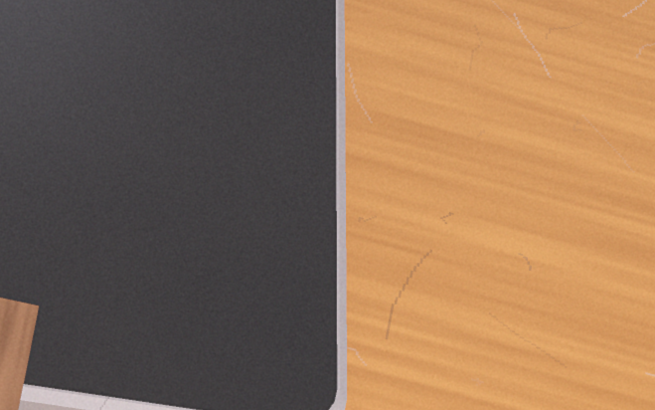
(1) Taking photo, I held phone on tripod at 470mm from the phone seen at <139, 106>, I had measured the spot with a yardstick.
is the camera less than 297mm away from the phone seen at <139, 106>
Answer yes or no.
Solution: no
